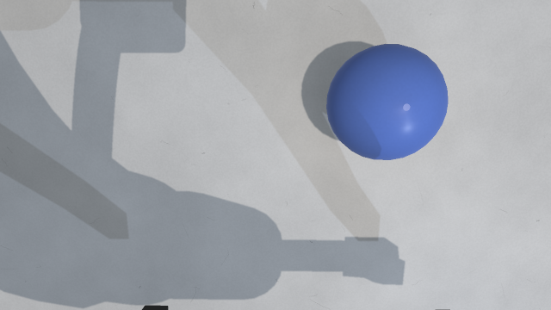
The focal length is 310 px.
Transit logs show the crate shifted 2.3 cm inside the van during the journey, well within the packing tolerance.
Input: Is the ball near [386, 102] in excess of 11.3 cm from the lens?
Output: no
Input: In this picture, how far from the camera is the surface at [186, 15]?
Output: 13.2 cm
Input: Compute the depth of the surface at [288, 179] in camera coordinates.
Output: 14.7 cm
